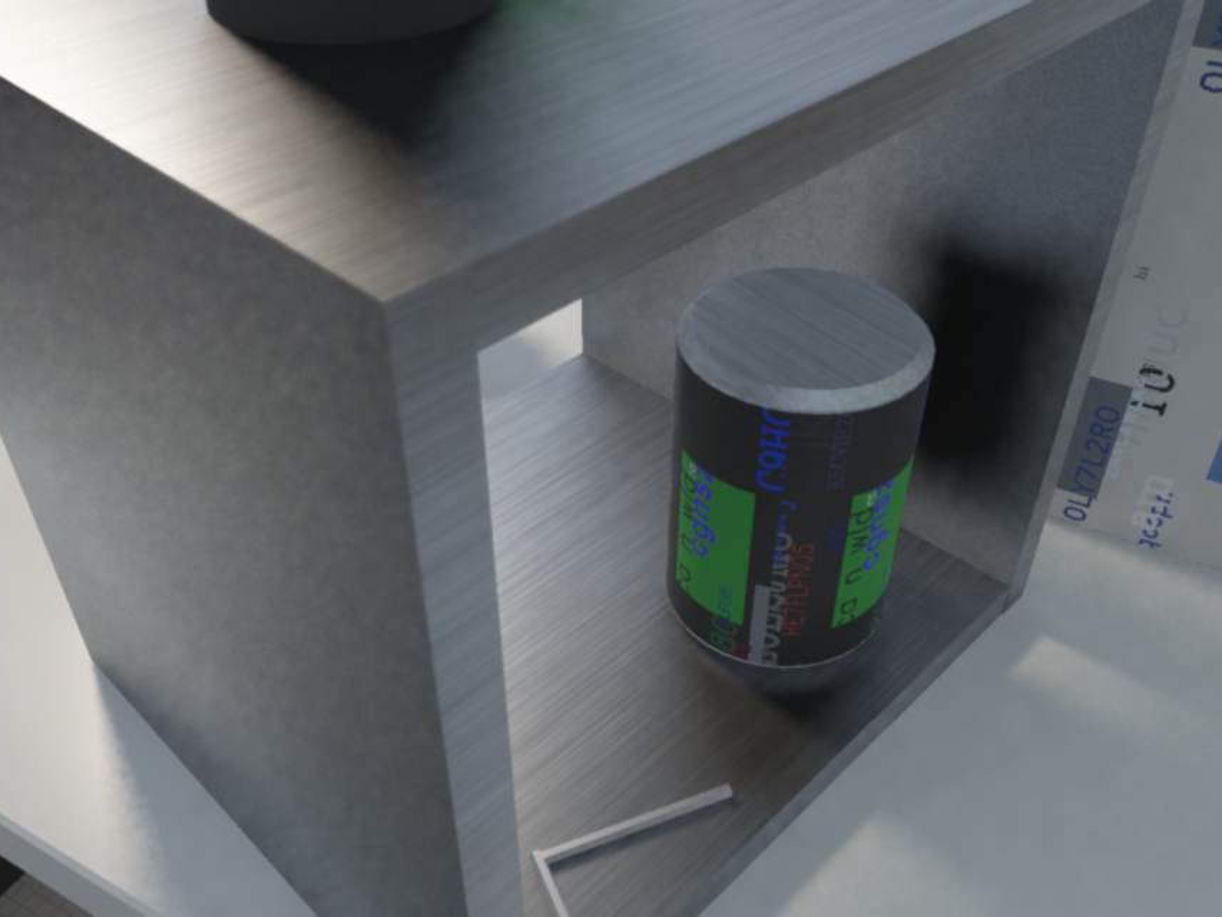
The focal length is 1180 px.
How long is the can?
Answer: approximately 4.9 inches
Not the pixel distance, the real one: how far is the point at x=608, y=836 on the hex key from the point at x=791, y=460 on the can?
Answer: approximately 4.6 inches
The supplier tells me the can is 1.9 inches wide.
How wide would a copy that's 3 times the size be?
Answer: 5.7 inches
